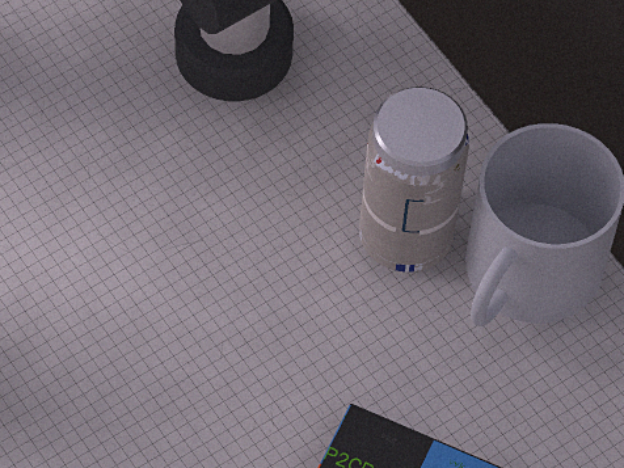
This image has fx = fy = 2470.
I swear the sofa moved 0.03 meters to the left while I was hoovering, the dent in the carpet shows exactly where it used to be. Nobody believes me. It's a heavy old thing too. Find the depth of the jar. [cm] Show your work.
True span ≈ 6.0 cm
Endpoints: (365, 171), (462, 187)
Apparent span = √((462 - 365)² + (187 - 171)²) = 98 px
Depth = focal length × true span / apparent span = 2470 × 6.0 / 98 = 151.2 cm
